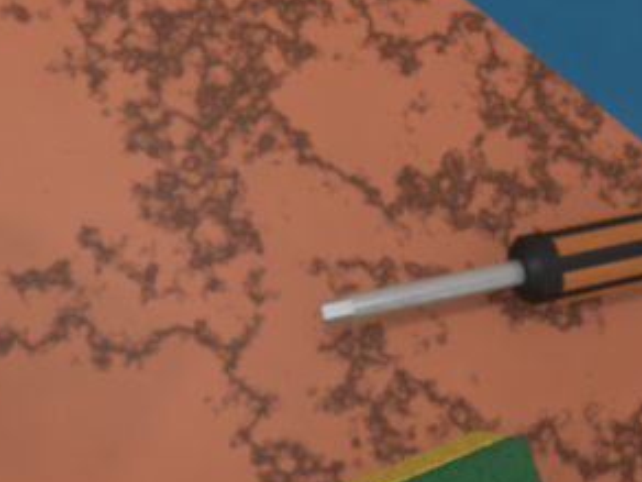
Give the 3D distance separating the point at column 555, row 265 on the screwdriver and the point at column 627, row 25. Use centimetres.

99.3 centimetres.

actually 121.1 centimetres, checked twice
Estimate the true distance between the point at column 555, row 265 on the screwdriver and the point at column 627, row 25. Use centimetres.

121.1 centimetres.

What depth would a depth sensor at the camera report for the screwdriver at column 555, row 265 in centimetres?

26.8 centimetres.

